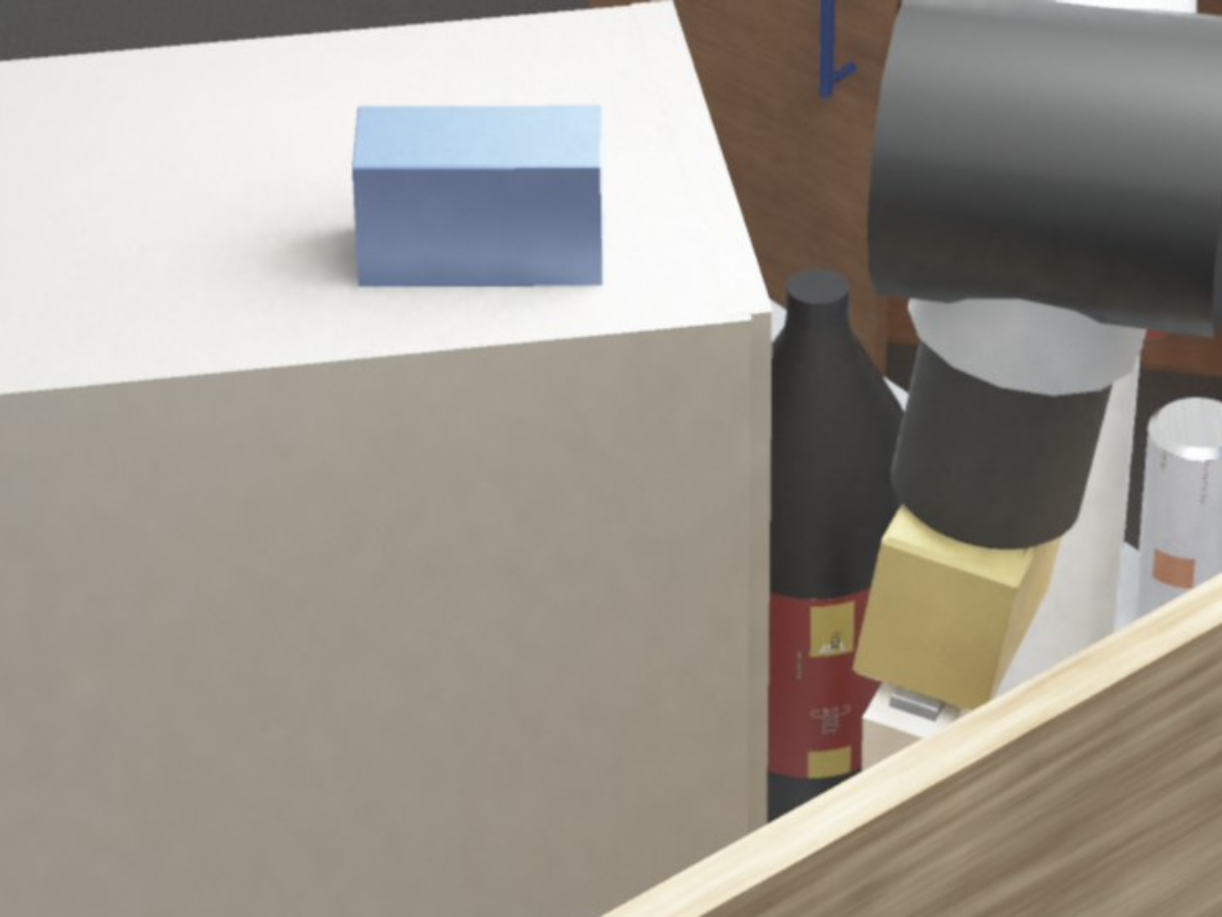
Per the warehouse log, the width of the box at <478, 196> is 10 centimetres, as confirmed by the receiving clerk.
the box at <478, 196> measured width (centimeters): 10
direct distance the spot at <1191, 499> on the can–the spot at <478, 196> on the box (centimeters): 76
